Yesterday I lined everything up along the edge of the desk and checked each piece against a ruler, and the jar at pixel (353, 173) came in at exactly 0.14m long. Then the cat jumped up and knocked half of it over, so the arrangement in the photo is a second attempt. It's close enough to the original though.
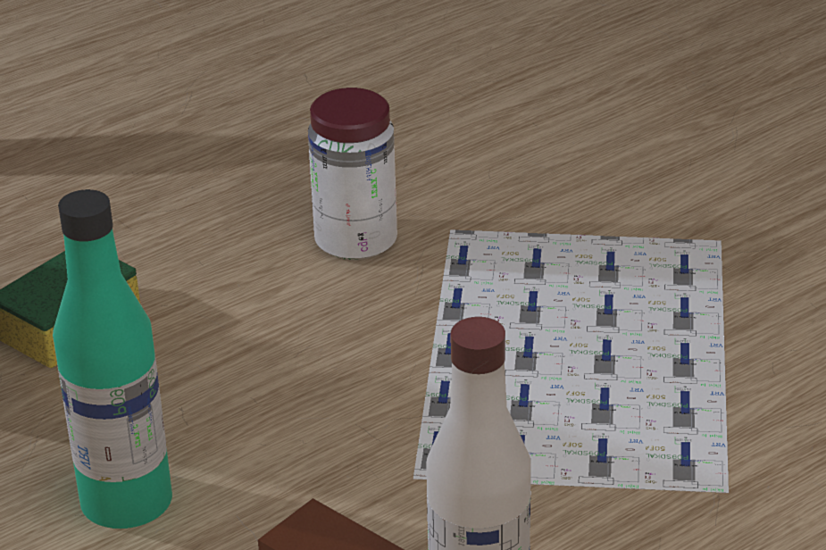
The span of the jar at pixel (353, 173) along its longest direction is 0.14m.
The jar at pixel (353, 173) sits 1.69m from the camera.
